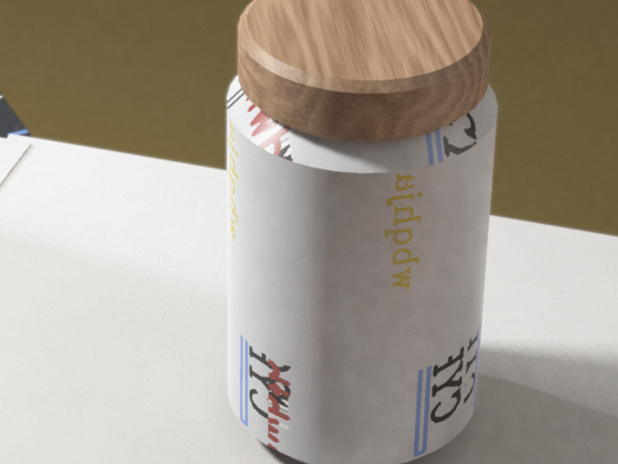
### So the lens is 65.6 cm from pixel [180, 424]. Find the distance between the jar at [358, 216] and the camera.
The camera is 58.3 cm from the jar at [358, 216].

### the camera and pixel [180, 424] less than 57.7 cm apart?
no

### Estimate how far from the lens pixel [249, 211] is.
The camera is 60.1 cm from pixel [249, 211].

